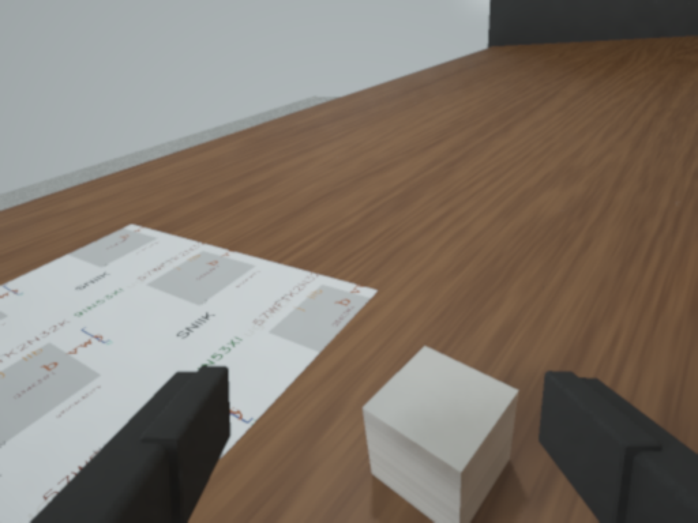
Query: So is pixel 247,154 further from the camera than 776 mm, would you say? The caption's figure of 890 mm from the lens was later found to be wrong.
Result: Nope.
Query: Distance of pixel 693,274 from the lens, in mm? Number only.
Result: 265
